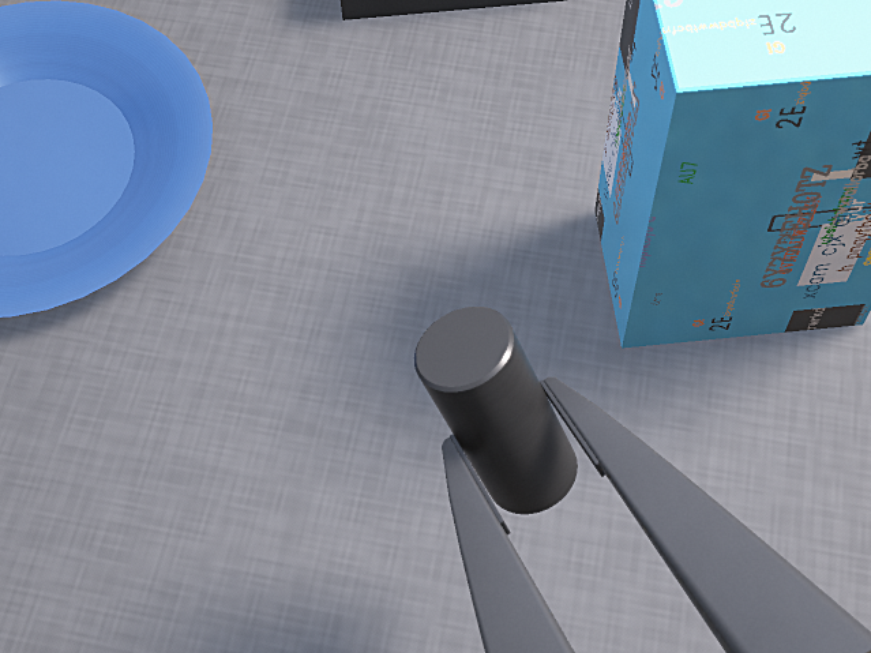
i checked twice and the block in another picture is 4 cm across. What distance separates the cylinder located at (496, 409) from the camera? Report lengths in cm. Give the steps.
Physical span ≈ 2.7 cm
Edge pixels: (454, 433), (541, 388)
Span in pixels = √((541 - 454)² + (433 - 388)²) = 98 px
Focal length ≈ 1340 px
Distance from the camera = focal length · physical span / span in pixels = 1340 · 2.7 / 98 = 36.9 cm
